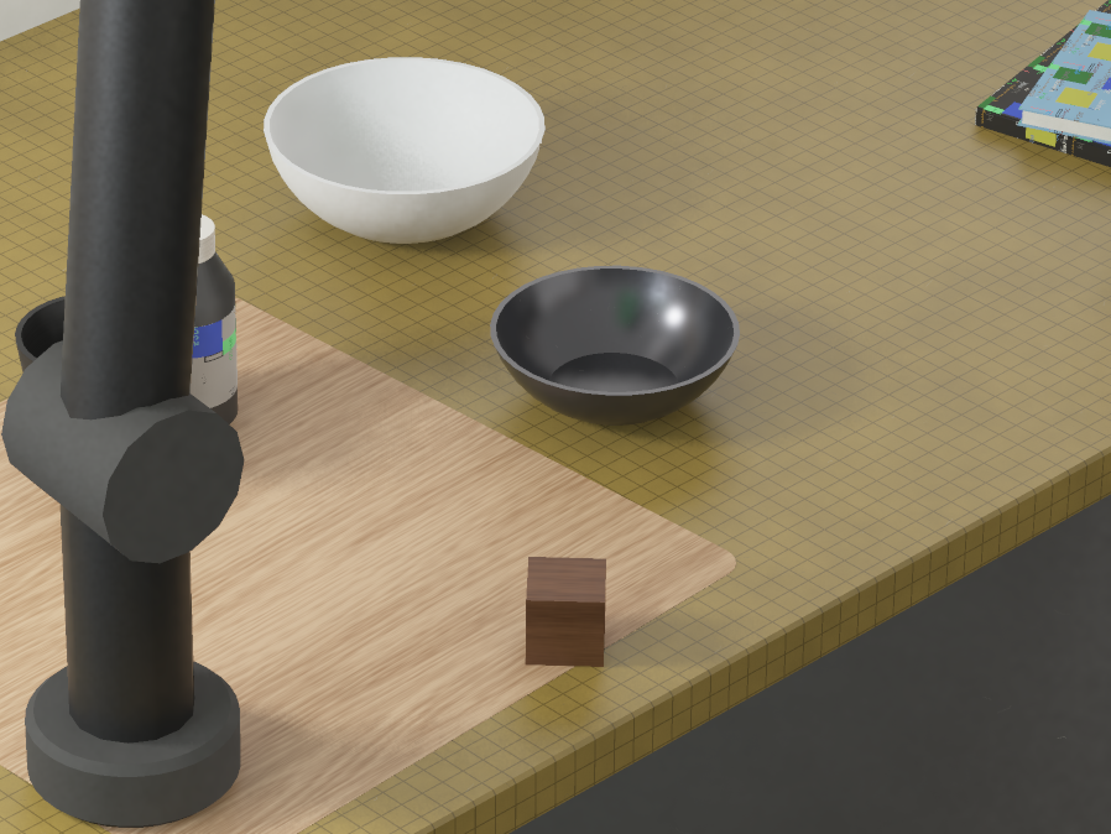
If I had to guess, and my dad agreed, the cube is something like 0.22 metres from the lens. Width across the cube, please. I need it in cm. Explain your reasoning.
Depth ≈ 248.8 cm
Edges: (525, 610), (603, 612)
Size in the image = √((603 − 525)² + (612 − 610)²) = 78 px
Focal length ≈ 5380 px
Physical size = depth × size in the image ÷ focal length = 248.8 × 78 ÷ 5380 = 3.6 cm
